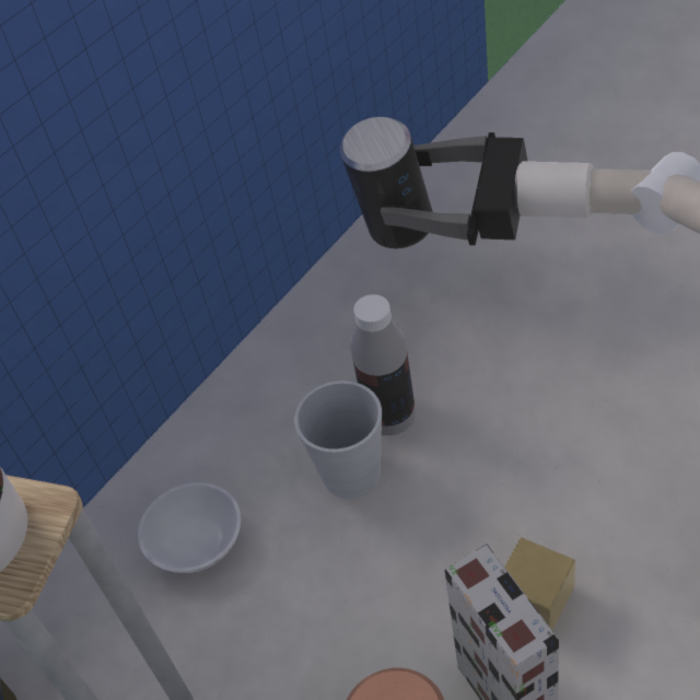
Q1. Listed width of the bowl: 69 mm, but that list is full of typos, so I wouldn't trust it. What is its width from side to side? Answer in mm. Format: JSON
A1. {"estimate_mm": 84}

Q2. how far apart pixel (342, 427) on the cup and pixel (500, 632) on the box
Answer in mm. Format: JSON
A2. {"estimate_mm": 324}

